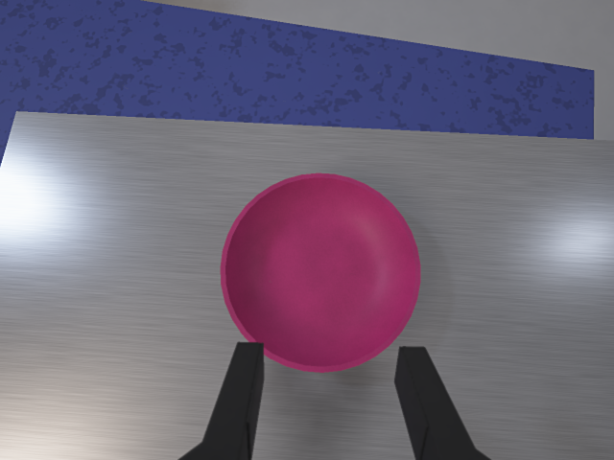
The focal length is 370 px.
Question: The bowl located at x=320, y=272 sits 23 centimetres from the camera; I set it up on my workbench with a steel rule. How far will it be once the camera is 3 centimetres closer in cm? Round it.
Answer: 20

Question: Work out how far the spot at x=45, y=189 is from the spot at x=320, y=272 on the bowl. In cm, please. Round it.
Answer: 19

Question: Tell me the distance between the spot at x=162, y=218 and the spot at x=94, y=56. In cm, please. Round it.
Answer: 14

